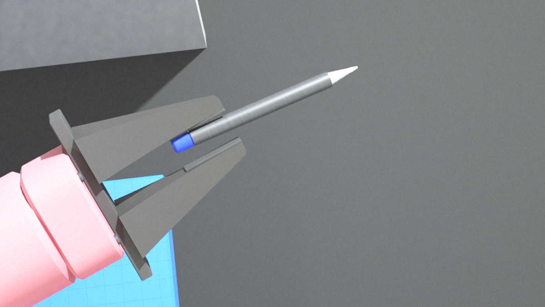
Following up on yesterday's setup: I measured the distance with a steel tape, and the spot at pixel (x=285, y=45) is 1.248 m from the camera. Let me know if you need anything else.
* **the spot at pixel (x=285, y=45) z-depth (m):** 1.248
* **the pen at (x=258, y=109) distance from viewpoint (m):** 0.42
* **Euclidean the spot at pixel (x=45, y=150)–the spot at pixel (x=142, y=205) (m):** 0.843
